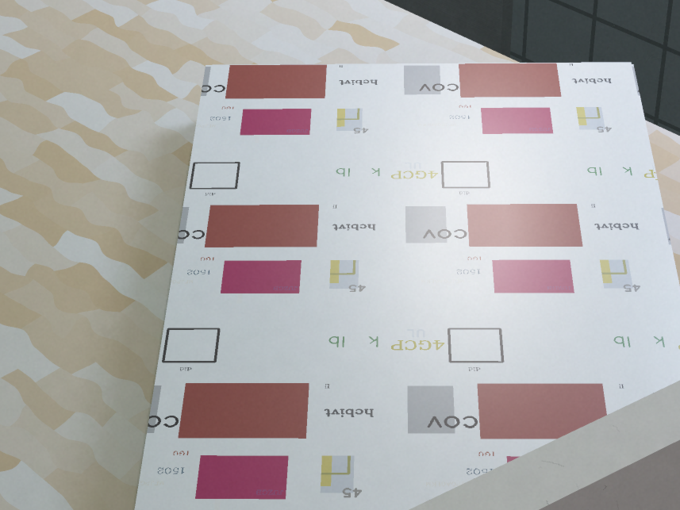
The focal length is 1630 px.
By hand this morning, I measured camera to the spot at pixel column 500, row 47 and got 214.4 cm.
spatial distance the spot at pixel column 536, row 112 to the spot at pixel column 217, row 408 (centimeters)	20.9
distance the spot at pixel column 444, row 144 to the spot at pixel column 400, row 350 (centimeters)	12.3
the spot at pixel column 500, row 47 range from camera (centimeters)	214.4
